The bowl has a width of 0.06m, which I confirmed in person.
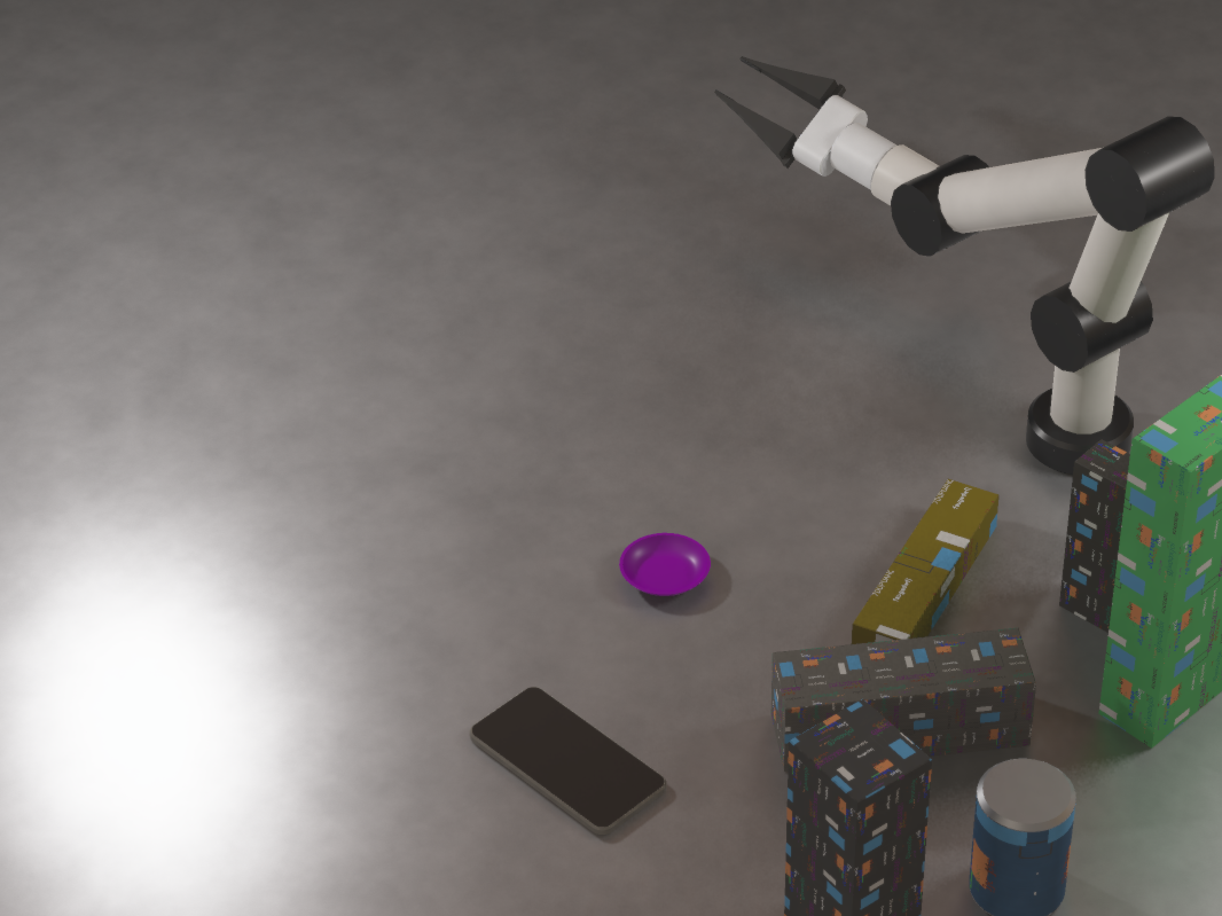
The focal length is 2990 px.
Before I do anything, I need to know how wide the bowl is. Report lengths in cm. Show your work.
Physical size = 6.0 cm (from the question)
There's nothing to calculate: the width is 6.0 cm.
